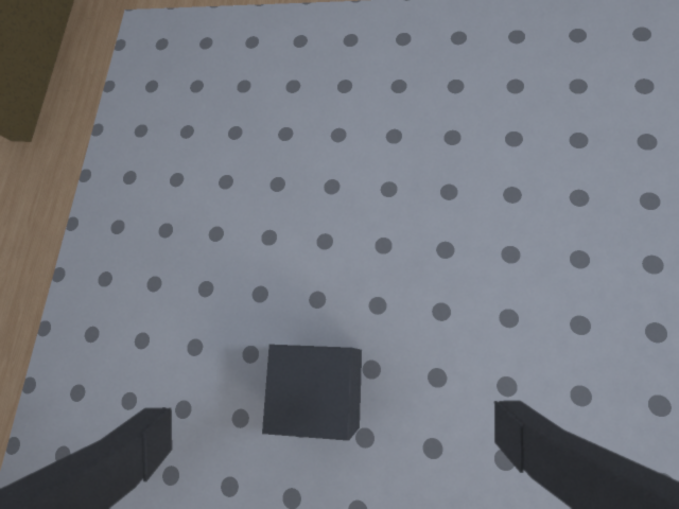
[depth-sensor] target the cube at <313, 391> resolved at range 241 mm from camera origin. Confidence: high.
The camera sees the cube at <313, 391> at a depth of 241 mm.
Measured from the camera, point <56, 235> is 1448 mm away.
